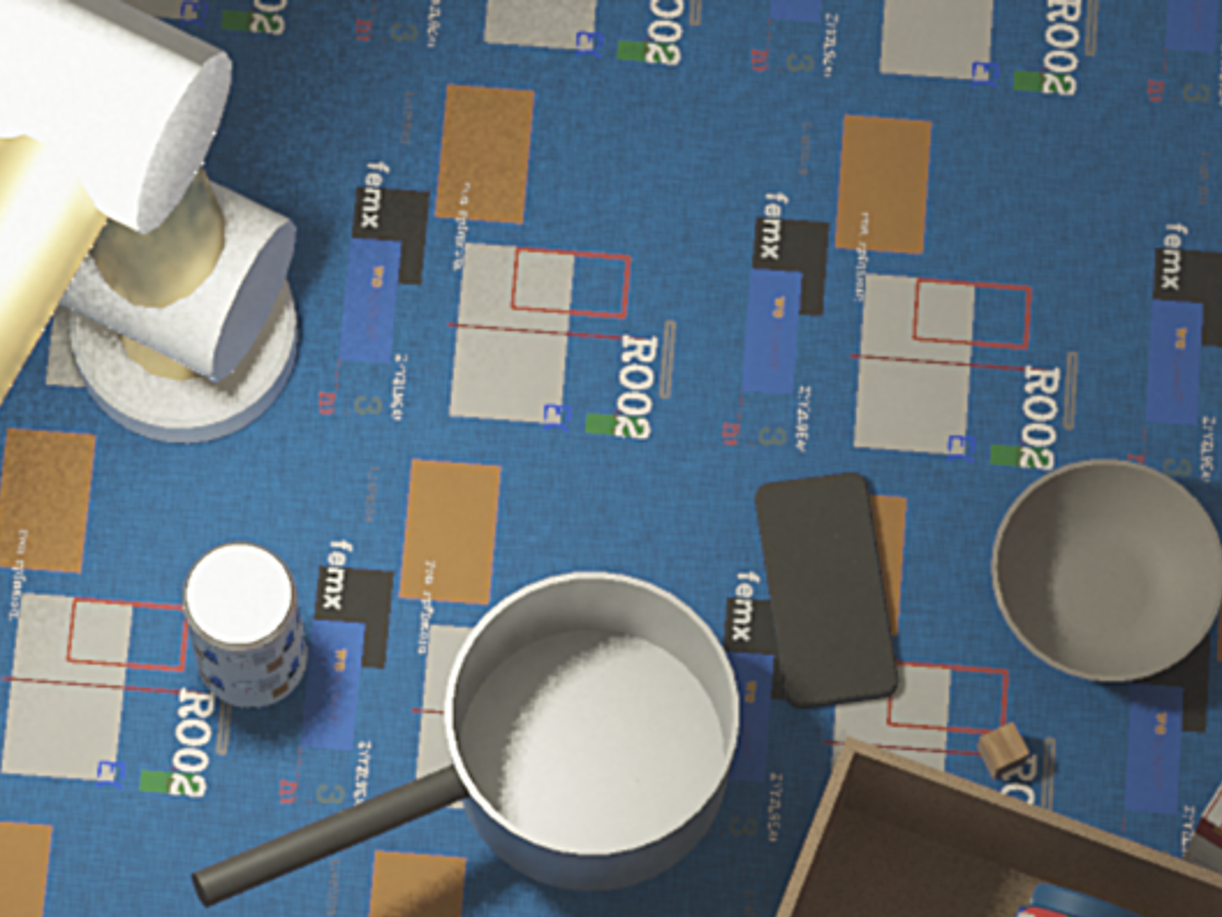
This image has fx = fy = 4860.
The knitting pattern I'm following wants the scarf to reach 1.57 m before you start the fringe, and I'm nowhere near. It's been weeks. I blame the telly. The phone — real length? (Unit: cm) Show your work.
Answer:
Depth ≈ 292.4 cm
Edge pixels: (809, 478), (844, 702)
Apparent span = √((844 − 809)² + (702 − 478)²) = 227 px
Real span = depth × apparent span / focal length = 292.4 × 227 / 4860 = 13.7 cm
